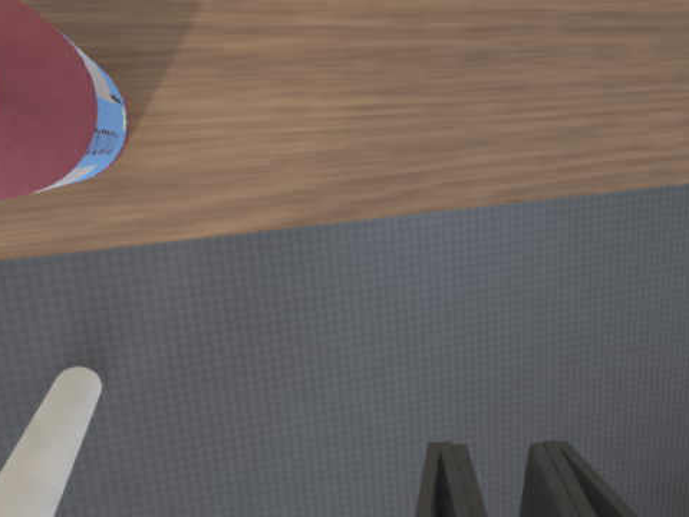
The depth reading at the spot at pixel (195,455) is 1225 mm.
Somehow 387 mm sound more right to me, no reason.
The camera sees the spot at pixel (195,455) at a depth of 1225 mm.
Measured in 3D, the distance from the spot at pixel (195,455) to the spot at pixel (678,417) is 1368 mm.
